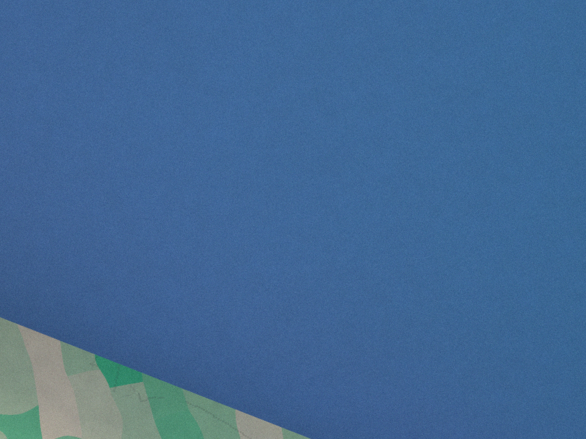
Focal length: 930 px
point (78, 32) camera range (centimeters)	28.4
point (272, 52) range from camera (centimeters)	26.6
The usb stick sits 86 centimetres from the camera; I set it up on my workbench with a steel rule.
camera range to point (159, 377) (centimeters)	38.5
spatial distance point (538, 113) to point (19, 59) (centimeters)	16.3
